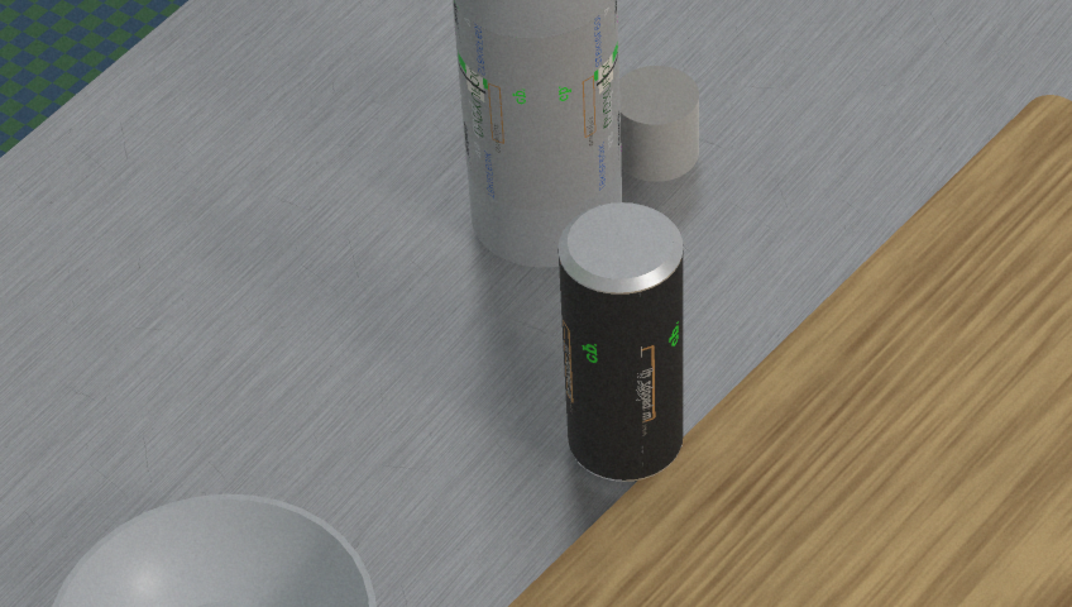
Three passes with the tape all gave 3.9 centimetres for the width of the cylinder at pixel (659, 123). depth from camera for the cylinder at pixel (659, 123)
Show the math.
Physical size ≈ 3.9 cm (given)
Endpoints: (621, 123), (698, 123)
Apparent size = 698 - 621 = 77 px
Focal length ≈ 2580 px
Distance from the camera = focal length * physical size / apparent size = 2580 * 3.9 / 77 = 130.7 cm
